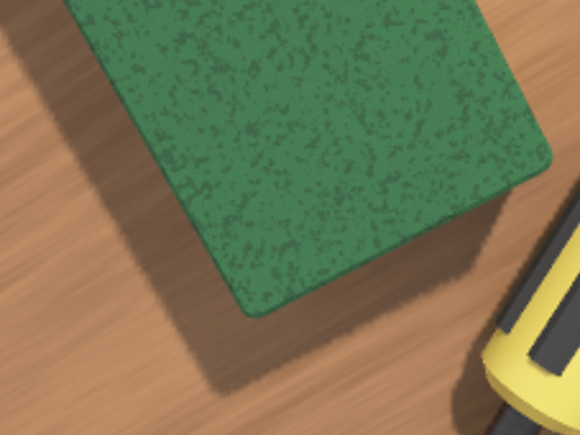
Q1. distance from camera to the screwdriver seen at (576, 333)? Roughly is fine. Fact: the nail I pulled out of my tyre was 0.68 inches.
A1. 8 inches

